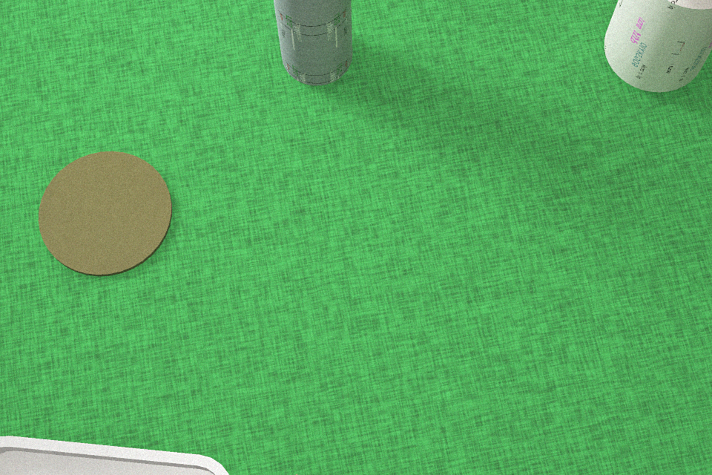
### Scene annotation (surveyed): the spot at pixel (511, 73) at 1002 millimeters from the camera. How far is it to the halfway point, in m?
0.501 m.

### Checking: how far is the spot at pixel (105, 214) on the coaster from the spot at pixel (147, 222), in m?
About 0.037 m.

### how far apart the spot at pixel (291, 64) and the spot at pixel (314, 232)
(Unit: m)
About 0.15 m.

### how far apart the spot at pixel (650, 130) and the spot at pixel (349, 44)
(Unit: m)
About 0.273 m.

